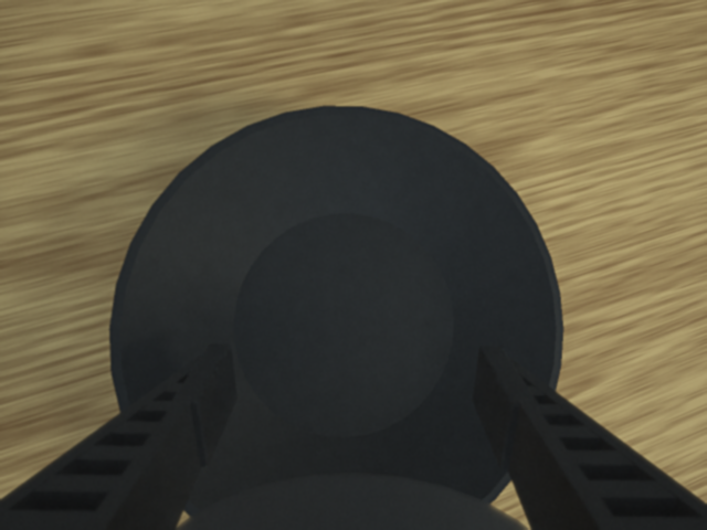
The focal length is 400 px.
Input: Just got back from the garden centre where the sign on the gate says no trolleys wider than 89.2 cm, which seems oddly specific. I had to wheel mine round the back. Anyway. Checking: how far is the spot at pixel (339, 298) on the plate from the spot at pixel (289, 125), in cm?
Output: Looks like 6.2 centimetres.
